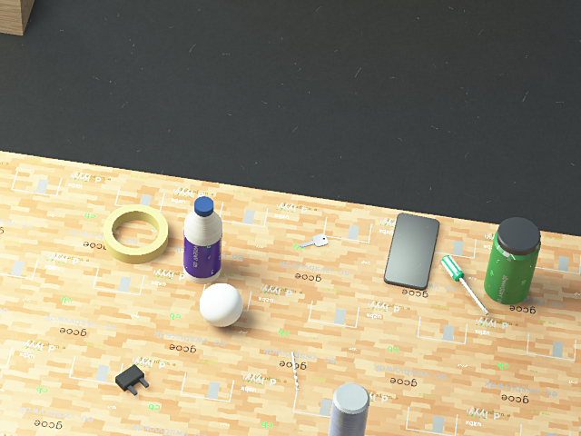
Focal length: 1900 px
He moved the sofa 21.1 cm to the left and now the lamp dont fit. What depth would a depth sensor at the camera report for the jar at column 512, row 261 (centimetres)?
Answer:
290 centimetres
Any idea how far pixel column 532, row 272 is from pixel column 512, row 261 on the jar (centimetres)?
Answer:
6 centimetres
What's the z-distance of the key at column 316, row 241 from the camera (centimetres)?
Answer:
305 centimetres
